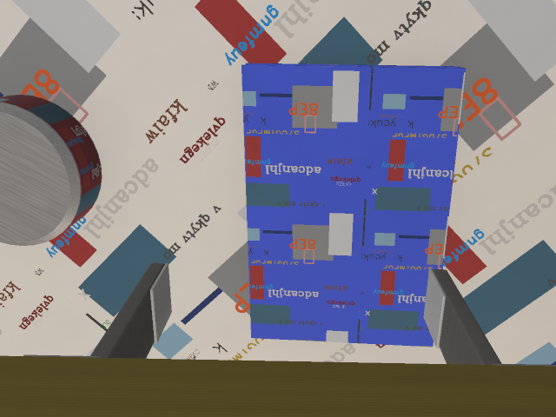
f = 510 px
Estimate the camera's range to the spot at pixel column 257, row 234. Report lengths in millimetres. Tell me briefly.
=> 310 mm or so.
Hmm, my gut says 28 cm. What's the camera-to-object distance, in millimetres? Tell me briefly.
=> Roughly 310 mm from the viewpoint.
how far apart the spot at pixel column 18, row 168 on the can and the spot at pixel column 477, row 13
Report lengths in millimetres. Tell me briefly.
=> Looks like 262 mm.
